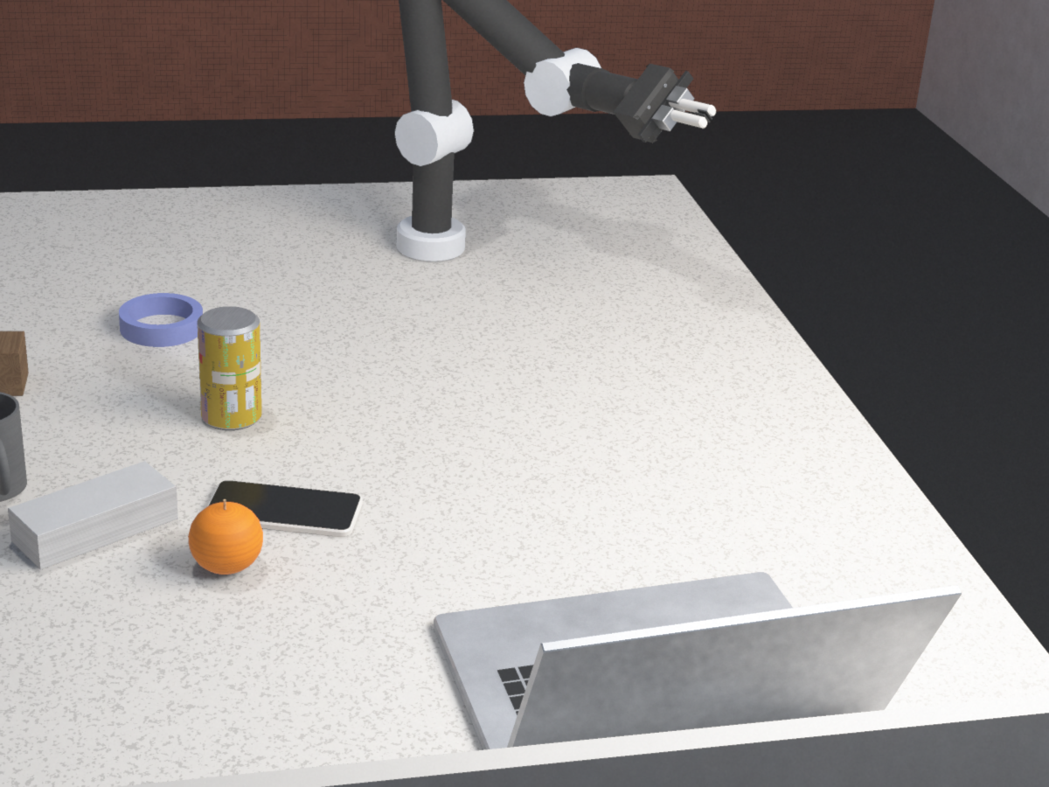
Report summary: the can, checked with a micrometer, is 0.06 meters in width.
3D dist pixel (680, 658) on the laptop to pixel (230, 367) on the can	0.68 meters
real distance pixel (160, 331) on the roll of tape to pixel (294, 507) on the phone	0.38 meters
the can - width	0.06 meters
